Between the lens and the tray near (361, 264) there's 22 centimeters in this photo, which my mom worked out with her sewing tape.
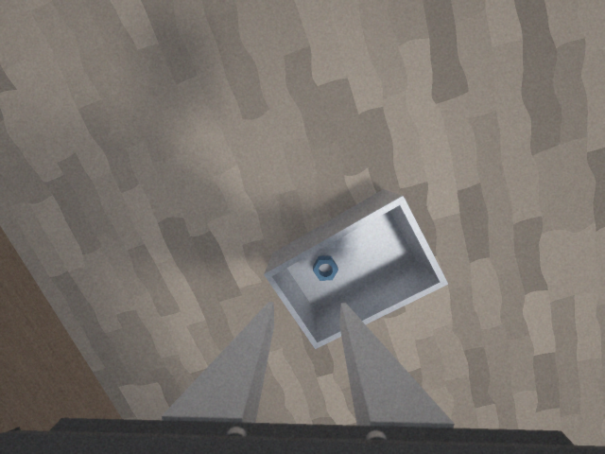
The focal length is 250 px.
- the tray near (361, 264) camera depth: 22 centimeters
